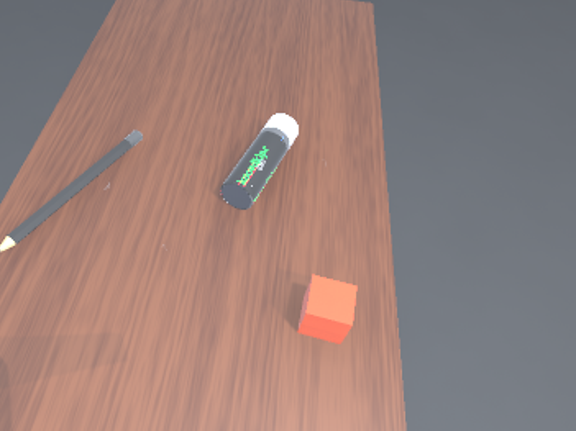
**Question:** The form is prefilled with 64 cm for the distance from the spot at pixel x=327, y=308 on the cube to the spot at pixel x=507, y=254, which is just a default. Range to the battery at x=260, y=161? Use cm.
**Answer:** It's about 27.9 cm away.

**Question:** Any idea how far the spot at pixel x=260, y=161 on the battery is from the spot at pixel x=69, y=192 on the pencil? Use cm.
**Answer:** About 11.2 cm.

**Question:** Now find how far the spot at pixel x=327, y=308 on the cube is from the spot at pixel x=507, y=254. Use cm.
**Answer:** They're about 12.9 cm apart.

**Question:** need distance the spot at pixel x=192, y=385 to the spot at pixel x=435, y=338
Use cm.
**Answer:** Somewhere around 12.5 cm.

